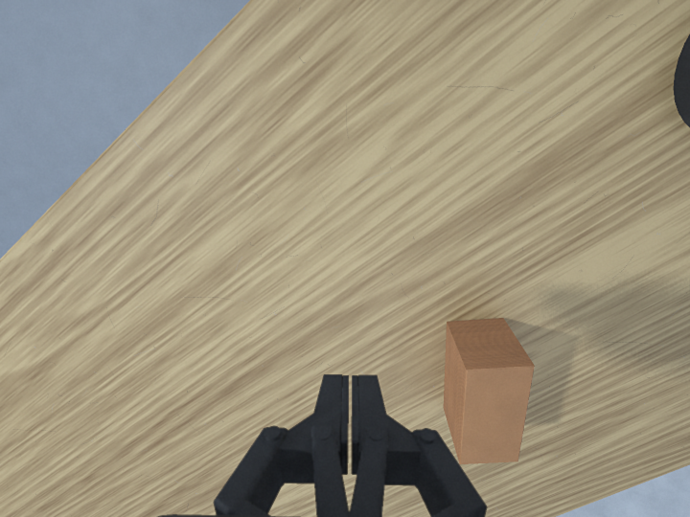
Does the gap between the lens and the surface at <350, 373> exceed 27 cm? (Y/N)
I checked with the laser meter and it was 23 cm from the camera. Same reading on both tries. N
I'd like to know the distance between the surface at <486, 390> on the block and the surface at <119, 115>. 86.4 cm
